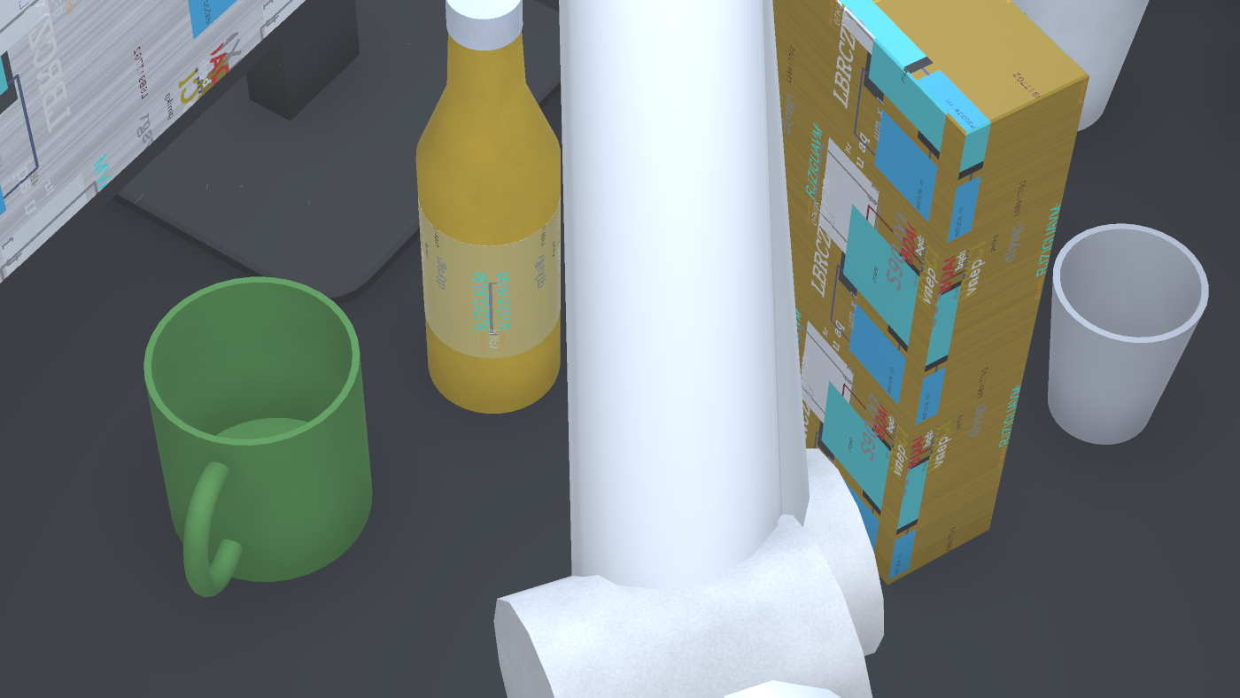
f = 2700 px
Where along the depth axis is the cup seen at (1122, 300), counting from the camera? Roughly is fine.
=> About 120 cm.
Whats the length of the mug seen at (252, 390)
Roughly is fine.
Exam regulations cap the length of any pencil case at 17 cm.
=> Around 13 cm, longest side.
